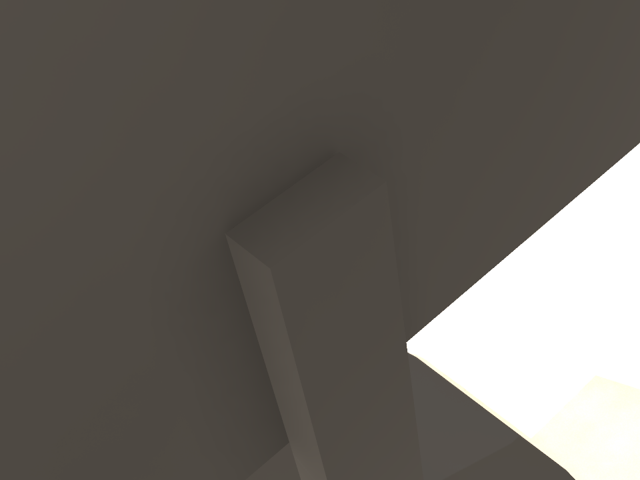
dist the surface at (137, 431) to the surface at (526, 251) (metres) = 0.394
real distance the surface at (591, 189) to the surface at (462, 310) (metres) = 0.15
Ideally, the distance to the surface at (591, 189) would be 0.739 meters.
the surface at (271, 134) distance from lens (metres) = 0.328
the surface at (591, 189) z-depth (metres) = 0.713
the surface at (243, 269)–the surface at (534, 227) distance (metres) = 0.212
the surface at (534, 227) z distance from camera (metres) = 0.499
